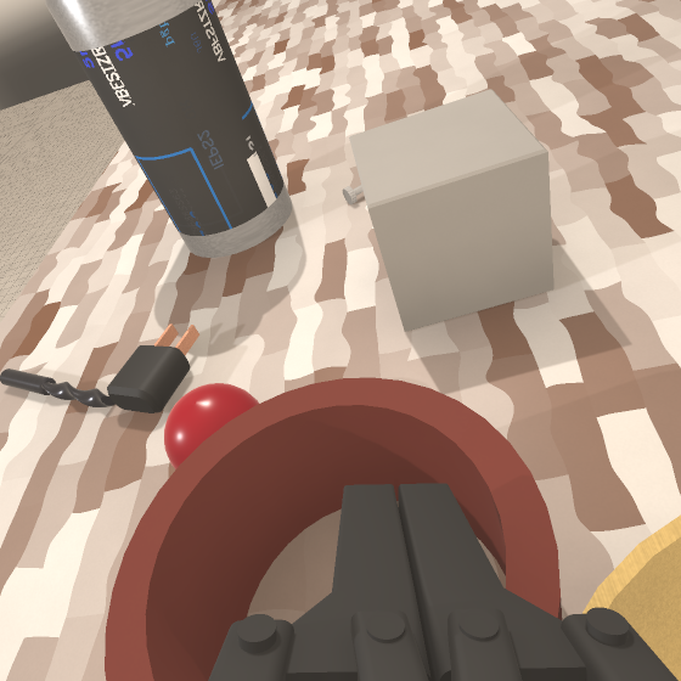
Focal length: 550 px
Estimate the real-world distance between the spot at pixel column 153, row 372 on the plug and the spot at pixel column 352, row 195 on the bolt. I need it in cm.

About 14.4 cm, straight-line.

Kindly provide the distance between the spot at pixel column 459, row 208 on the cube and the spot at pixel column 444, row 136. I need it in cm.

It's about 3.4 cm.

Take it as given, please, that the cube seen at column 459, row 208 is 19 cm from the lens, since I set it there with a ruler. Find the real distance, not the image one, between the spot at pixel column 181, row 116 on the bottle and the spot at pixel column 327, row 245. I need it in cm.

I get 9.3 cm.

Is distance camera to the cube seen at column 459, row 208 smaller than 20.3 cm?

Yes

